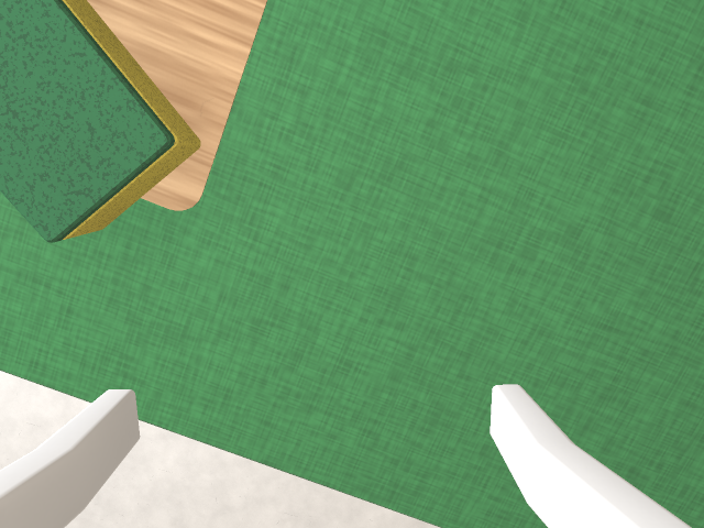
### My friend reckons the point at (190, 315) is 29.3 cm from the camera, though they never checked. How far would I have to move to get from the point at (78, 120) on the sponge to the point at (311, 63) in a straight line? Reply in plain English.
From the point at (78, 120) on the sponge to the point at (311, 63) it is 9.1 cm.

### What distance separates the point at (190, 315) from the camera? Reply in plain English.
The range from the camera to the point at (190, 315) is 22.2 cm.

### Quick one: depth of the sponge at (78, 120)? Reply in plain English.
Along the camera's viewing axis, the sponge at (78, 120) is 16.8 cm out.

